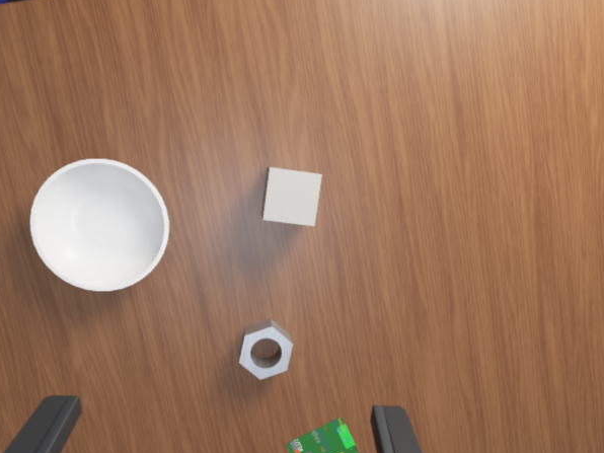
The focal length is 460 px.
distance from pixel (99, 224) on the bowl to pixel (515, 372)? 374 mm
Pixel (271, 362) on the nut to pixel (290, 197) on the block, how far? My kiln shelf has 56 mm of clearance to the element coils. 138 mm
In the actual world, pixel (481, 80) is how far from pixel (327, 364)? 265 mm
